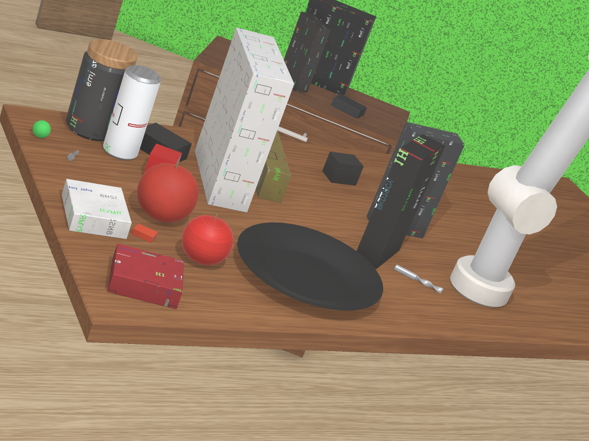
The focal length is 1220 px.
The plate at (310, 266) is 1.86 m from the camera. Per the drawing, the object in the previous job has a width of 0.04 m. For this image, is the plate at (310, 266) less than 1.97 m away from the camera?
Yes

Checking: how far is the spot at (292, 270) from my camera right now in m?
The depth is 1.83 m.

